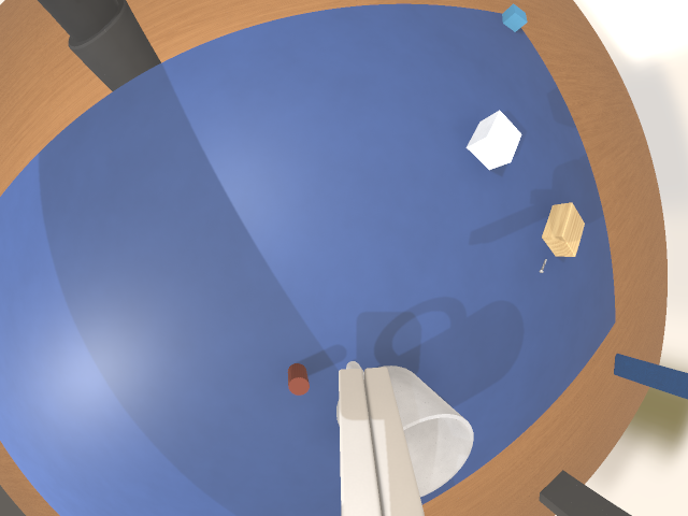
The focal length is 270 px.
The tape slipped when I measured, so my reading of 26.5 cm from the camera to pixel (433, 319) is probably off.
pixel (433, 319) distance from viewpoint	24.2 cm
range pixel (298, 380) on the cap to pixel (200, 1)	162.5 cm
